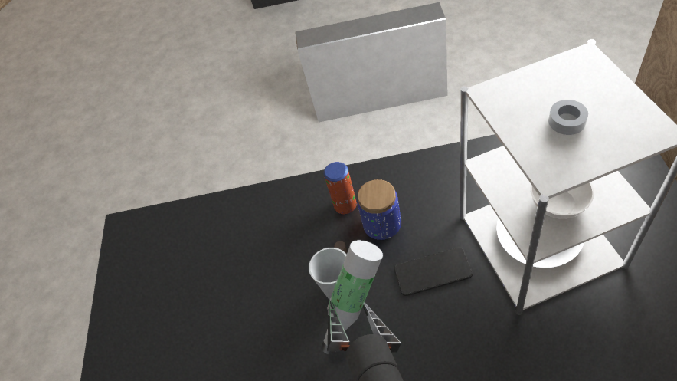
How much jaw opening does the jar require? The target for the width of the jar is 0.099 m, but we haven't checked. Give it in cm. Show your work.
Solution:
Depth ~ 114.7 cm
Endpoints: (360, 213), (398, 205)
Apparent span = sqrt((398 - 360)**2 + (213 - 205)**2) = 39 px
Focal length ~ 550 px
Actual span = depth * apparent span / focal length = 114.7 * 39 / 550 = 8.1 cm
